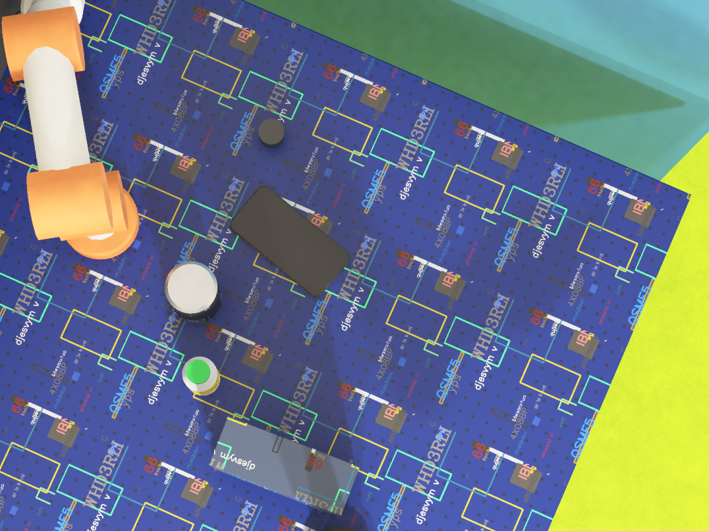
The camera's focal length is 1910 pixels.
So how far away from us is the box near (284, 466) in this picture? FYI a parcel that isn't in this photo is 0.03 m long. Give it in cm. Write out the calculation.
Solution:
True span ≈ 16.9 cm
Endpoints: (217, 441), (349, 492)
Span in pixels = √((349 - 217)² + (492 - 441)²) = 142 px
Distance from the camera = focal length × true span / span in pixels = 1910 × 16.9 / 142 = 227.3 cm
